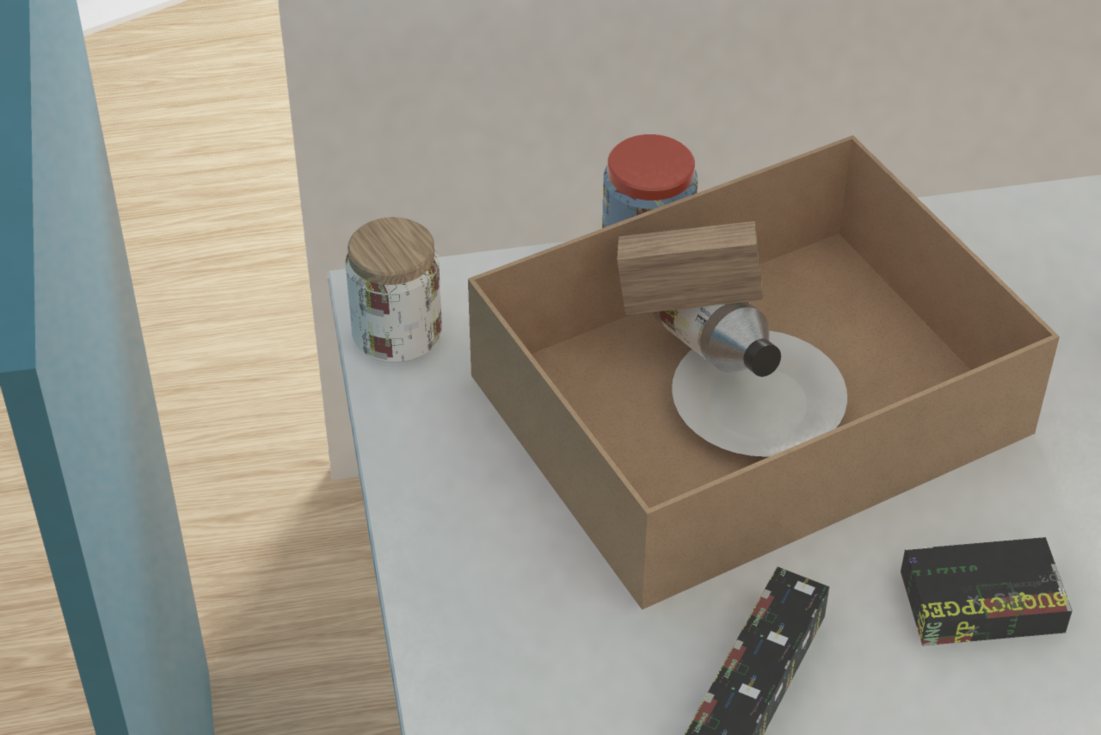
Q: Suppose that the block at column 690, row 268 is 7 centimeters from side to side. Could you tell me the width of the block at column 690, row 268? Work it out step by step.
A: True size = 7.0 cm, as given
No estimate is needed, so the answer is 7.0 cm.
